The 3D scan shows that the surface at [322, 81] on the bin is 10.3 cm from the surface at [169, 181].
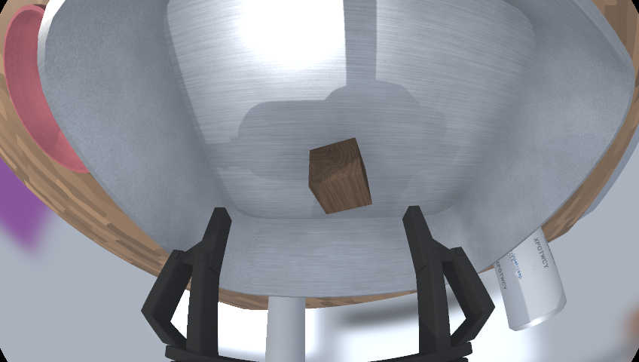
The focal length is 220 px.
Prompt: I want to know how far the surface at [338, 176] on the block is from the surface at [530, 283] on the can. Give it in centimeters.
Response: Straight line: 17.1 cm.

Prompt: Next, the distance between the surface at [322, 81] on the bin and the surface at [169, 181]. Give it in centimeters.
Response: Using the given value, 10.3 cm.

